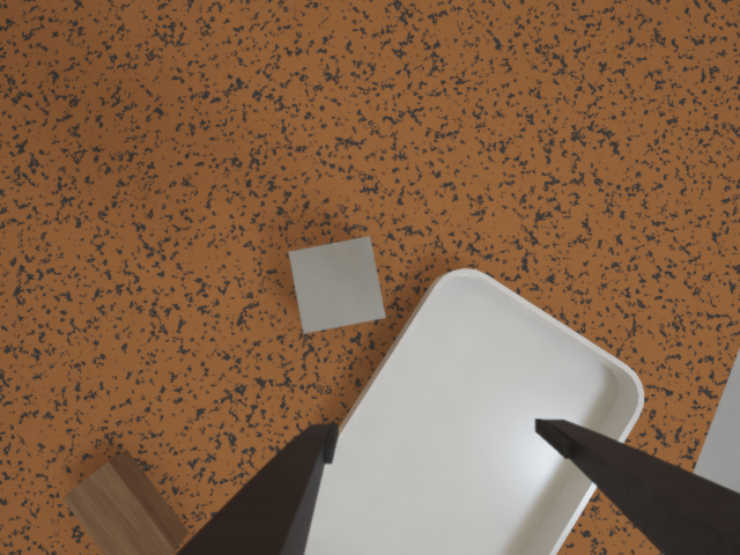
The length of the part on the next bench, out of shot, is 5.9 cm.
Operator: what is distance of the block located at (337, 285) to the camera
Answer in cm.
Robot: roughly 22.1 cm
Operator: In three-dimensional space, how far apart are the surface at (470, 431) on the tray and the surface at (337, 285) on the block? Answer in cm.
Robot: roughly 13.7 cm
